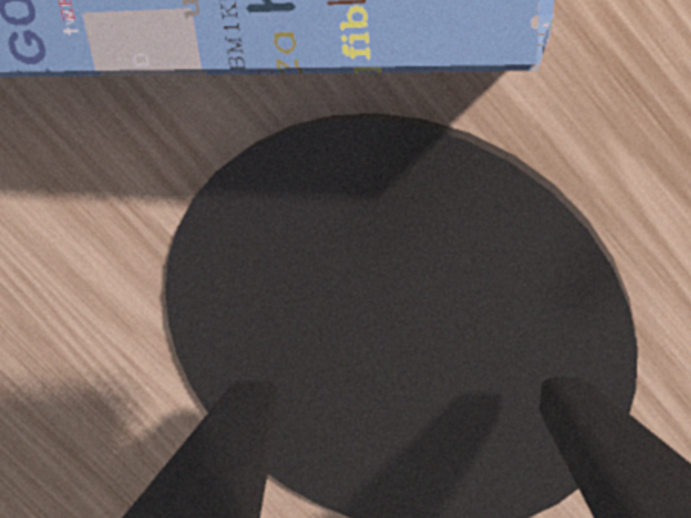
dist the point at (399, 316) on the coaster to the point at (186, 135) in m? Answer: 0.053 m
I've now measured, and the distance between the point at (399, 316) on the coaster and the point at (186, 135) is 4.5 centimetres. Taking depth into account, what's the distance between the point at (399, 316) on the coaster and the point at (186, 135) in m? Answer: 0.045 m
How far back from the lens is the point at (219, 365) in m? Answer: 0.13 m
